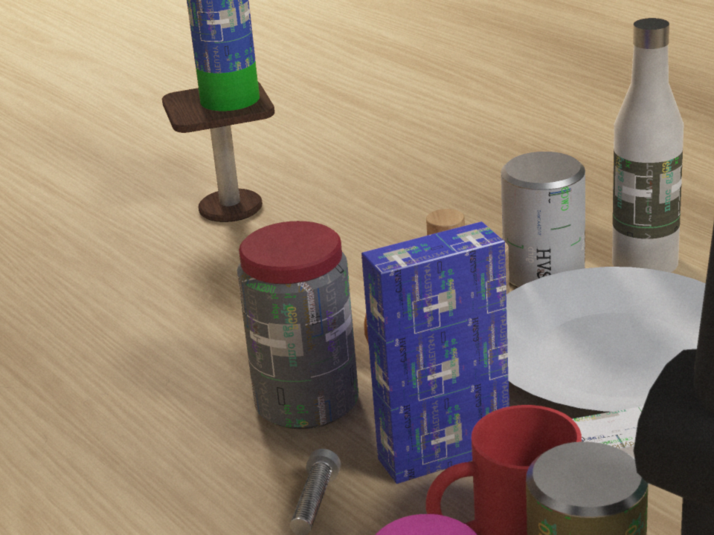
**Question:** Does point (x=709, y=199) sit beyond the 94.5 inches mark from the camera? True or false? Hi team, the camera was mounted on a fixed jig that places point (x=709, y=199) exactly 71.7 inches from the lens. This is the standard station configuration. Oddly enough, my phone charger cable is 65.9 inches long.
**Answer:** False

